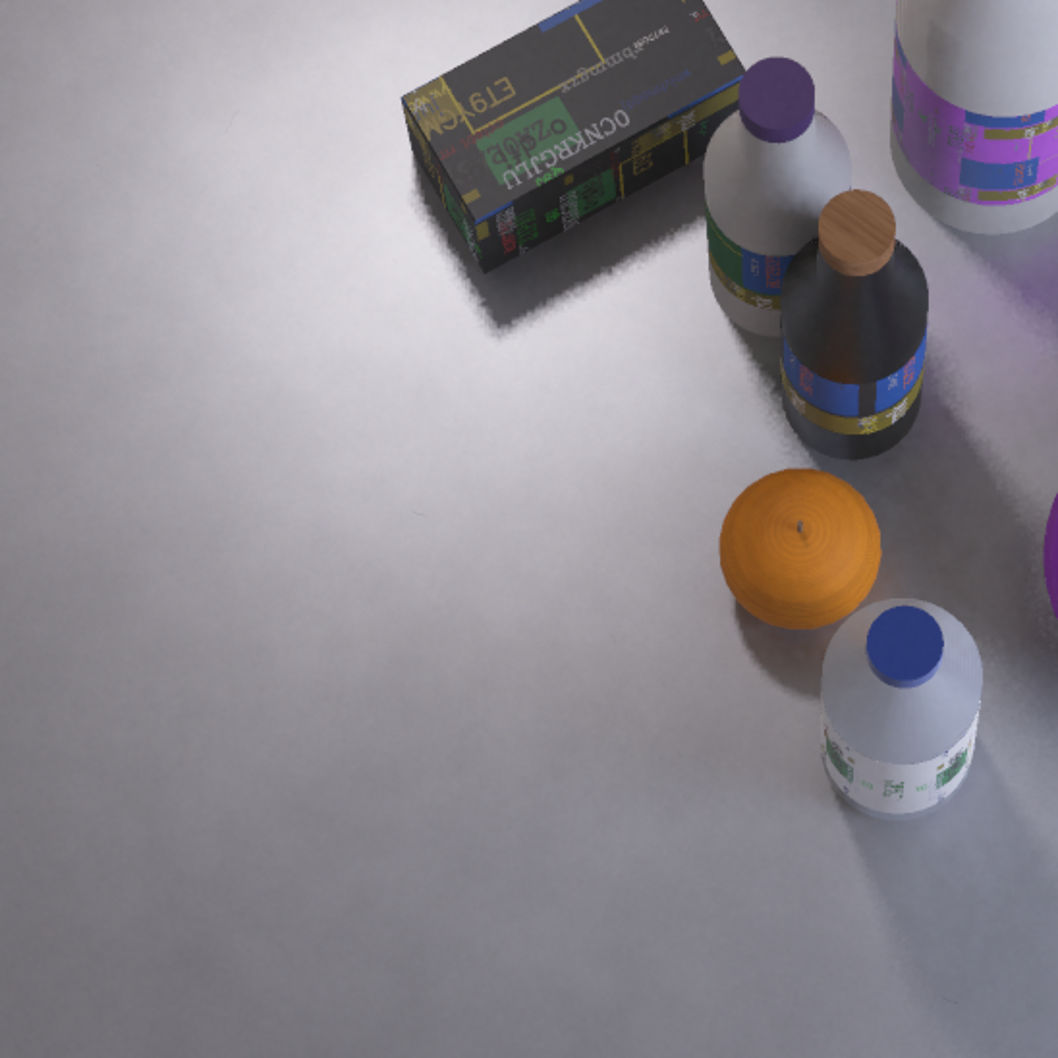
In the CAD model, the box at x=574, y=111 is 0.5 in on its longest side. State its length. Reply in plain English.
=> 0.5 in can't be right. It looks like about 0.5 ft.
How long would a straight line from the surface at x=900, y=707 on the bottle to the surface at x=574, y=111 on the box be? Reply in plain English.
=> About 1 ft apart.
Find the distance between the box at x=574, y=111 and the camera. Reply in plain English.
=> 7.5 ft.
